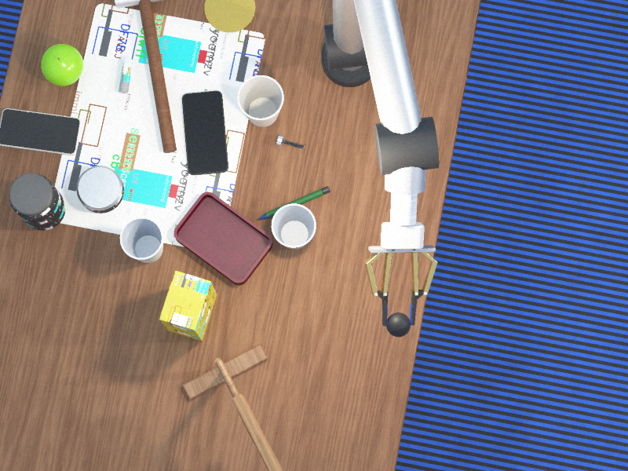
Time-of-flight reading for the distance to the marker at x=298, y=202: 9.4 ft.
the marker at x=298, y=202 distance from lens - 9.4 ft
